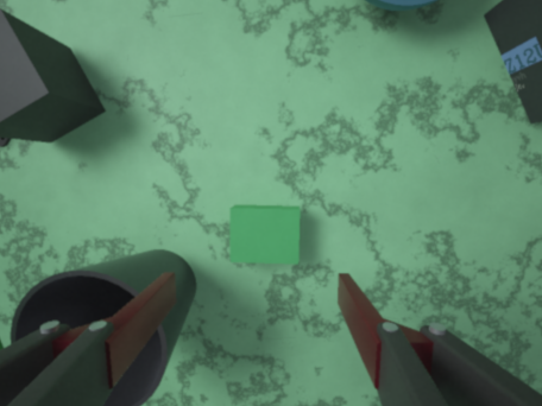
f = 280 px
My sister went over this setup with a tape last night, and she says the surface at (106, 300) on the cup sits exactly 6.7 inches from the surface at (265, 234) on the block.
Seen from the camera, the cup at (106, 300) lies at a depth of 11.1 inches.
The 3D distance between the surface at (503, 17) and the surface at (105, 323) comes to 14.2 inches.
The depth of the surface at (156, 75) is 11.3 inches.
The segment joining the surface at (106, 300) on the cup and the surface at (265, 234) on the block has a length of 6.7 inches.
